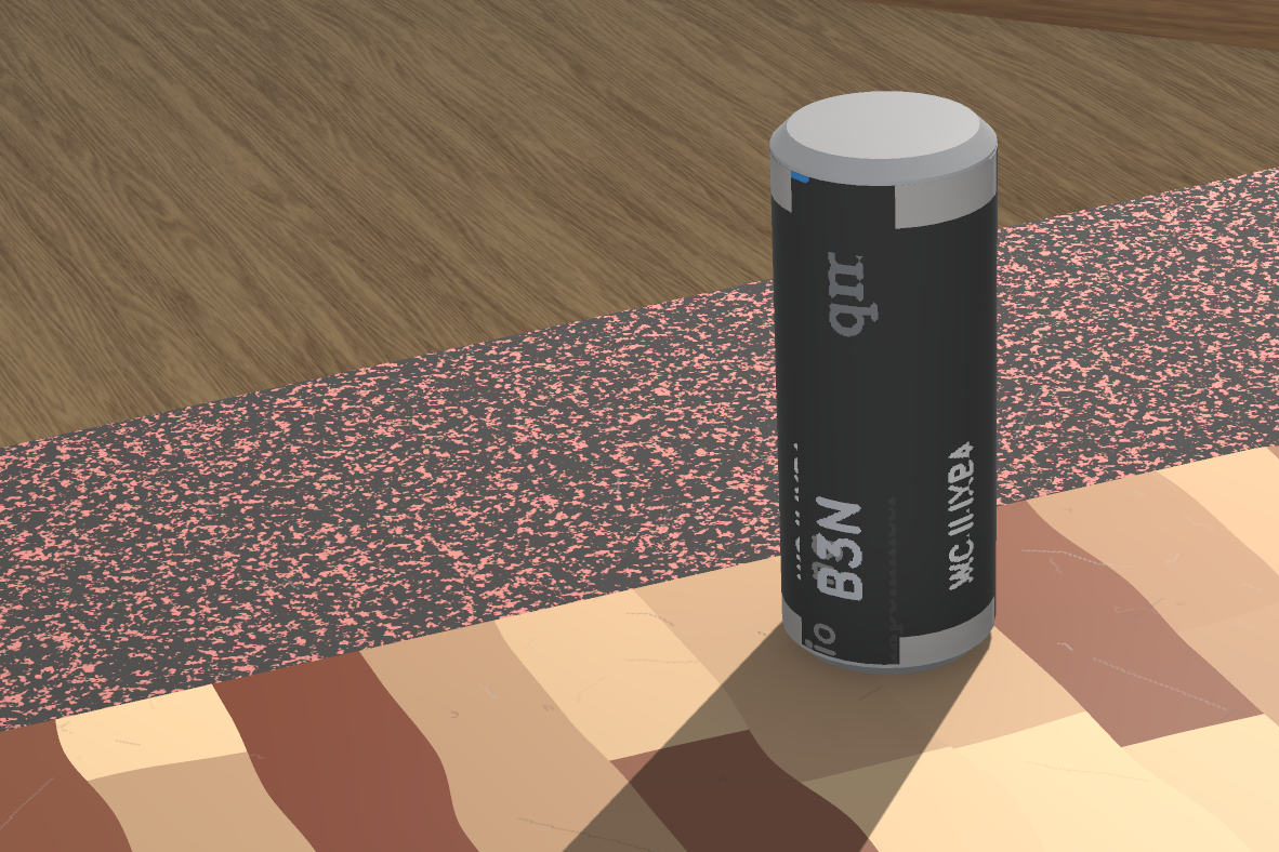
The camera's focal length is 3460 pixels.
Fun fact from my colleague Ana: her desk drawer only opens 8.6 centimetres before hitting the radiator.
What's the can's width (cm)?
It's about 5.2 centimetres across.
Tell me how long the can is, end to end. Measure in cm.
14 centimetres, roughly.
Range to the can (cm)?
80.3 centimetres from the camera.
